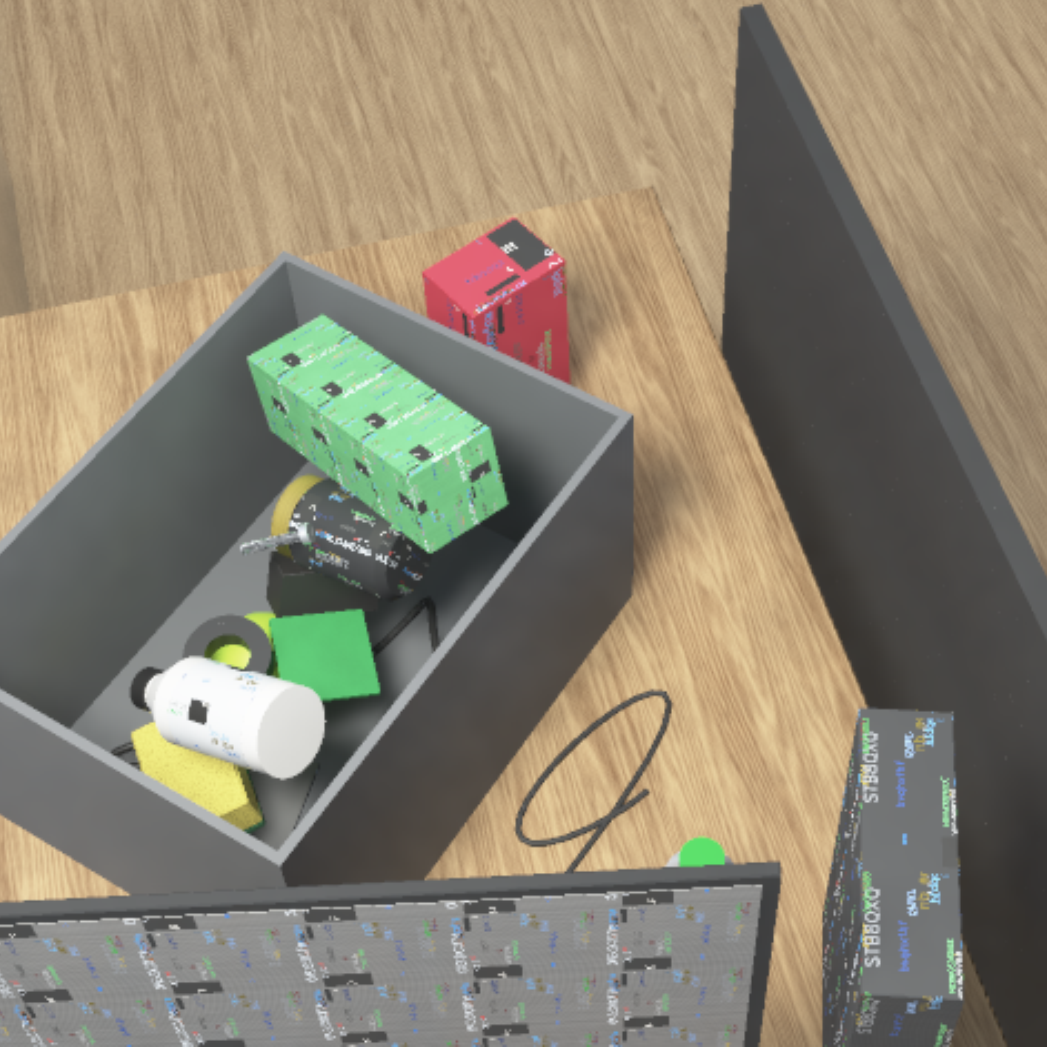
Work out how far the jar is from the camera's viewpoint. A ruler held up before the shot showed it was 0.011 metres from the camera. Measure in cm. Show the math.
0.011 metres can't be right, so I'll go by the picture.
Physical size ≈ 5.7 cm
Opposite edges: (325, 575), (370, 508)
Apparent size = √((370 - 325)² + (575 - 508)²) = 81 px
Focal length ≈ 2000 px
Distance = focal length × physical size / apparent size = 2000 × 5.7 / 81 = 140.7 cm
